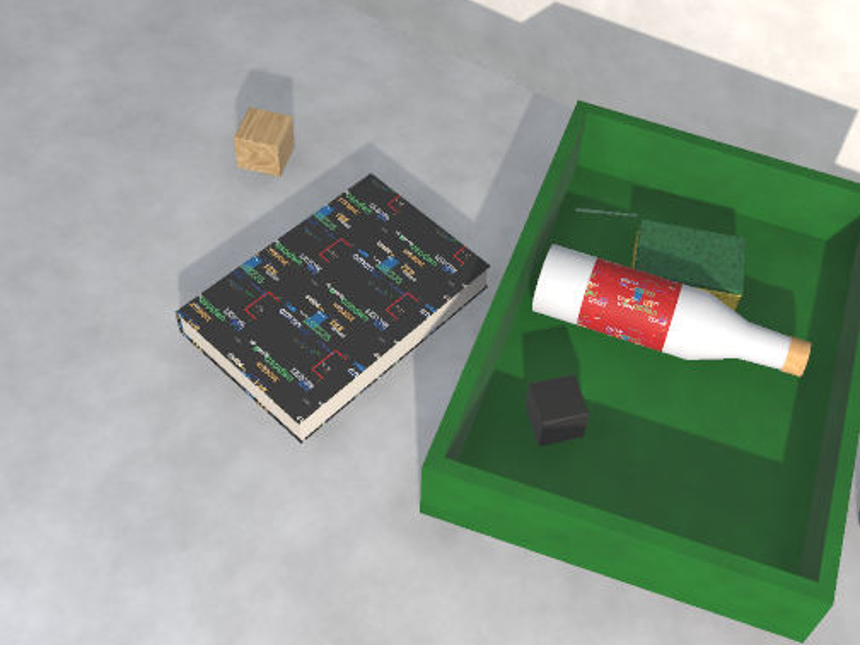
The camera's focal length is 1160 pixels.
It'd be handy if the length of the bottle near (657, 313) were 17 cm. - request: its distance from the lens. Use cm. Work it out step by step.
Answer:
Actual size ≈ 23.1 cm
Edges: (539, 276), (806, 360)
Size in pixels = √((806 - 539)² + (360 - 276)²) = 280 px
Depth = focal length · actual size / size in pixels = 1160 · 23.1 / 280 = 95.7 cm
